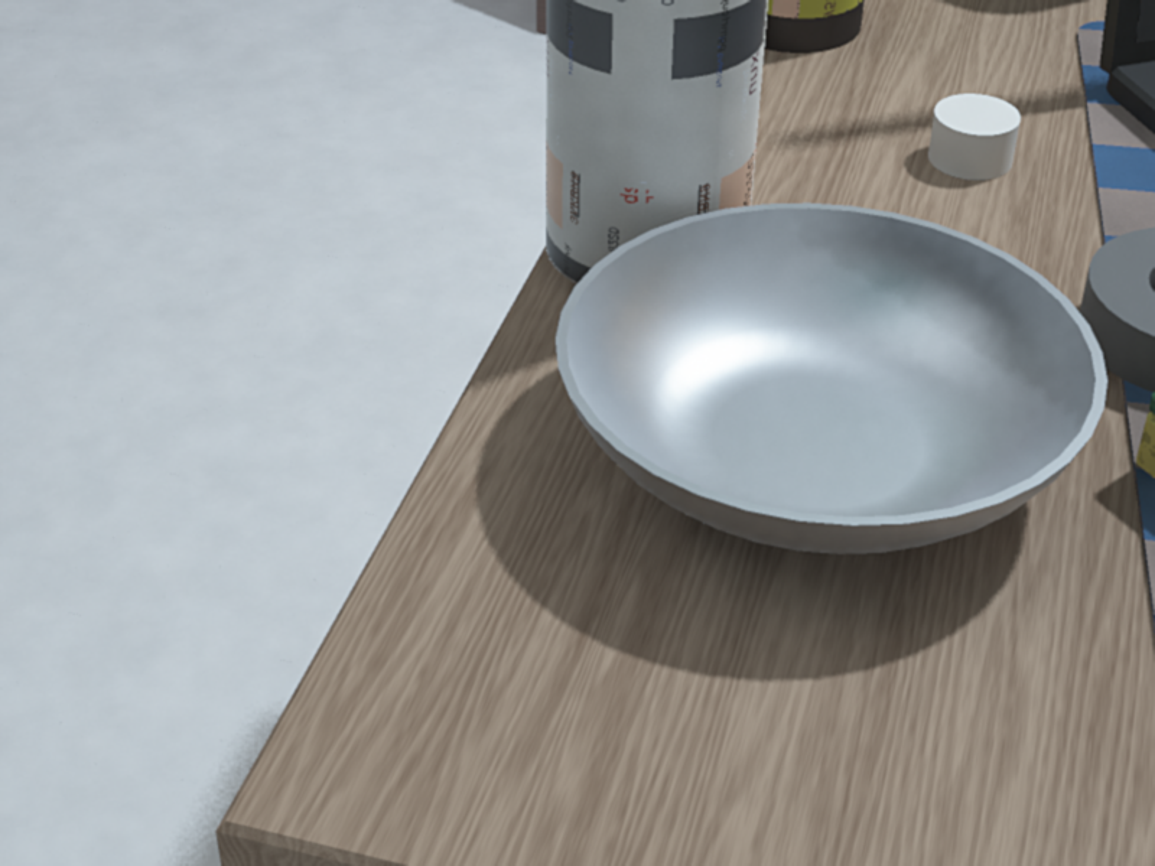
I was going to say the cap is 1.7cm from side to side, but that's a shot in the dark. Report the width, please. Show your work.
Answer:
Depth: about 65.1 cm
Opposite edges: (932, 129), (1015, 144)
Span in the image = sqrt((1015 - 932)^2 + (144 - 129)^2) = 84 px
Focal length: about 1870 px
True span = depth * span in the image / focal length = 65.1 * 84 / 1870 = 2.9 cm
